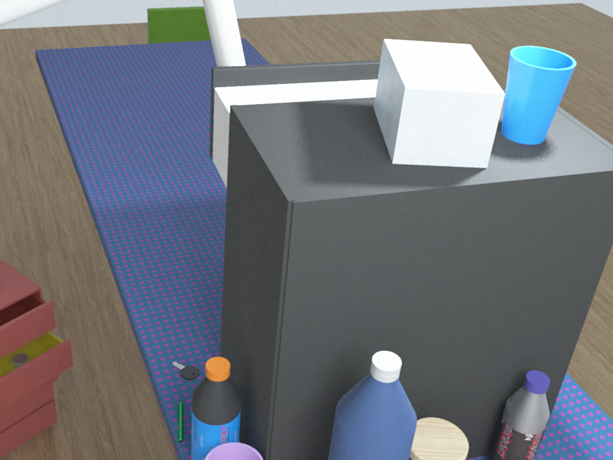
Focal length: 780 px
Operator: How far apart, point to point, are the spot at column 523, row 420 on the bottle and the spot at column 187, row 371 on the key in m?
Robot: Approximately 0.501 metres.
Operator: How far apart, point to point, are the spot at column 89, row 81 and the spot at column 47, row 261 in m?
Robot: Approximately 1.044 metres.
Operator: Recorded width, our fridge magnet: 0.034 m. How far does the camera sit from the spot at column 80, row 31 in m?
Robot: Approximately 4.973 metres.
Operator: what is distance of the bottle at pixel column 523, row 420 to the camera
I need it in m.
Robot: Approximately 1.004 metres.
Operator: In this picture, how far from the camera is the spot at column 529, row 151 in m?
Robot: Approximately 0.911 metres.
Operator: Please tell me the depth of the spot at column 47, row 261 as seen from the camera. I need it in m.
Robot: Approximately 2.919 metres.
